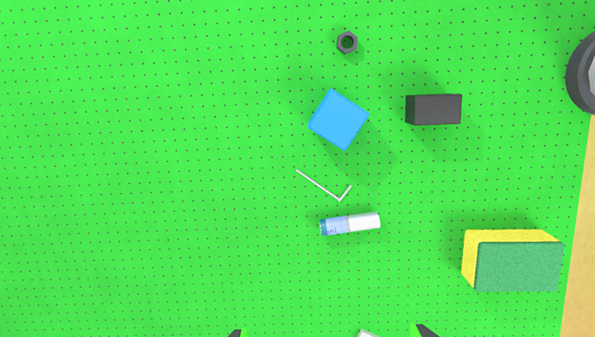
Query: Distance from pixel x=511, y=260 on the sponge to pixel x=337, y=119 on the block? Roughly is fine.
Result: approx. 0.24 meters
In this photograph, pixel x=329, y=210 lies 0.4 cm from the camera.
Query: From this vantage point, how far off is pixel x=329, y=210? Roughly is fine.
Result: That 0.4 cm doesn't fit this picture. I'd estimate 0.4 meters.
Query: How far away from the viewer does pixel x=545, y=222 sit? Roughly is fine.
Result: approx. 0.39 meters
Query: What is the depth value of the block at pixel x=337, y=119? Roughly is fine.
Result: approx. 0.33 meters
